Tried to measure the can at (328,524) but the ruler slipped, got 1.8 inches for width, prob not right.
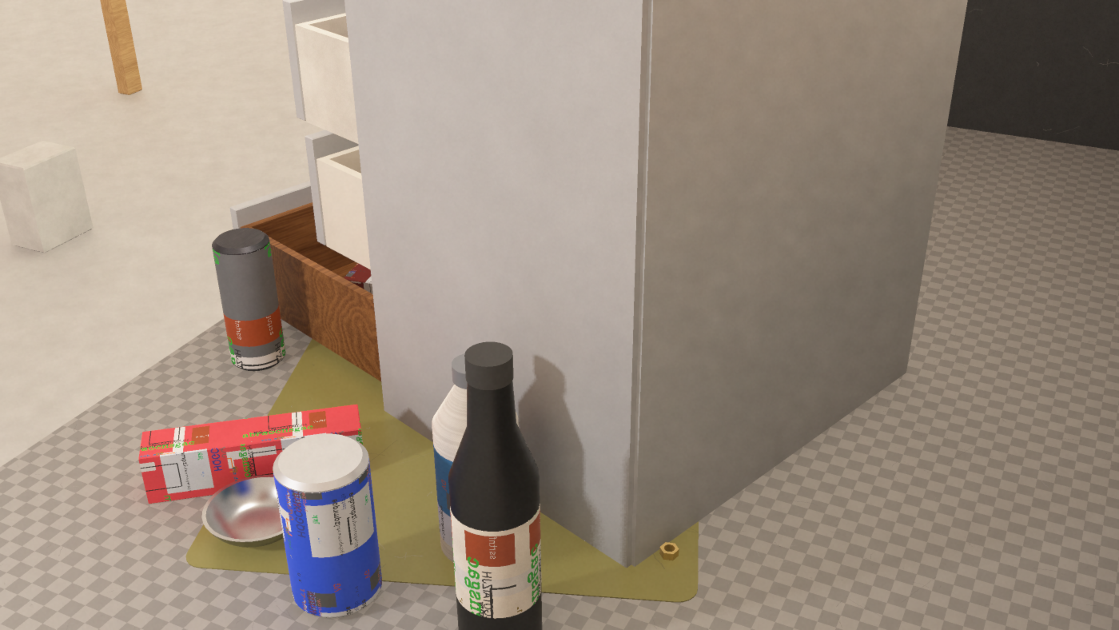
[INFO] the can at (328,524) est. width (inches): 2.5
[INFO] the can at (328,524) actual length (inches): 5.2
